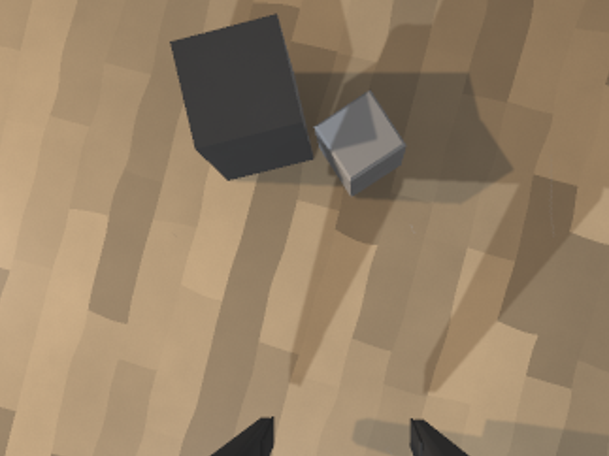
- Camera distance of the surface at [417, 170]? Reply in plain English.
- The camera is 19 centimetres from the surface at [417, 170].
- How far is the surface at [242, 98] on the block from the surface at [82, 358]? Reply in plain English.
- About 12.9 centimetres.
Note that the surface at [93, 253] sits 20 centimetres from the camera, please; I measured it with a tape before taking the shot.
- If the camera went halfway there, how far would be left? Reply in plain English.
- Going by the figure you gave, it's 10 centimetres.
